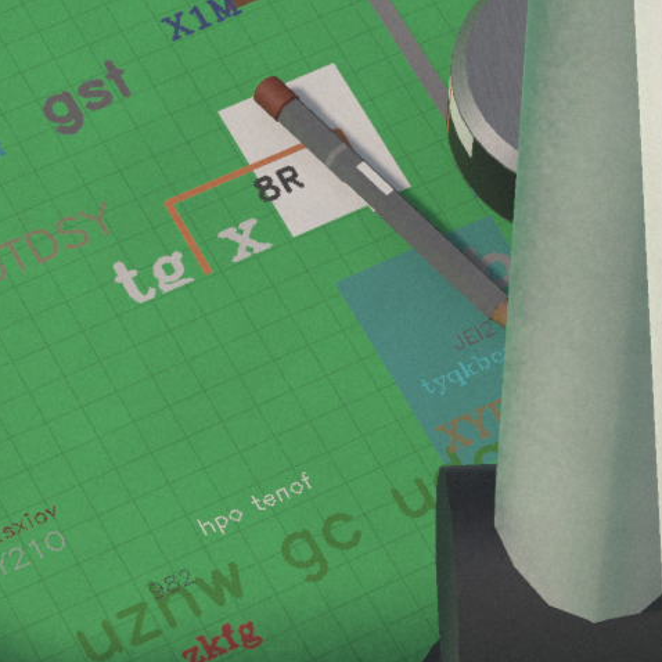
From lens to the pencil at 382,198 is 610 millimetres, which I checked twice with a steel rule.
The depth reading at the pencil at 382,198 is 610 millimetres.
